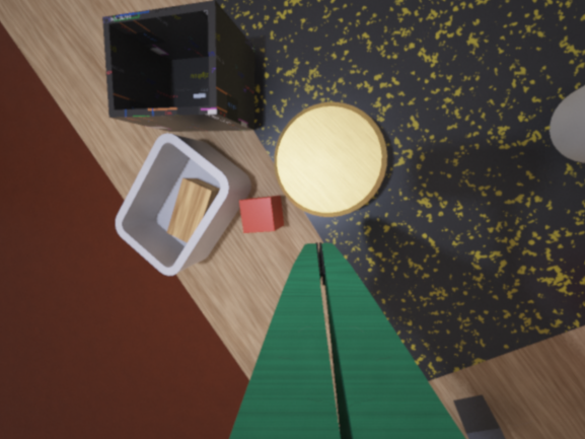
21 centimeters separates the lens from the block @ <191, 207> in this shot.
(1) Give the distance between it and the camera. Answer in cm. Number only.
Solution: 21
